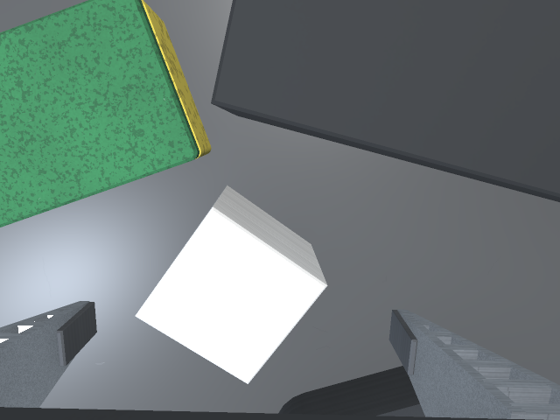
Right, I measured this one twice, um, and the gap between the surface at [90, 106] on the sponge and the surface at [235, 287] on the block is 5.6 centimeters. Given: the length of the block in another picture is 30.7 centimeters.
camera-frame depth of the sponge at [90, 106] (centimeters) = 8.7
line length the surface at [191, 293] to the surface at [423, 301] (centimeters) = 8.5
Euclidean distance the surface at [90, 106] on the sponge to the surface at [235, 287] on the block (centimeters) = 5.6
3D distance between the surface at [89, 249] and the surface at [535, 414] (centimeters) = 12.3
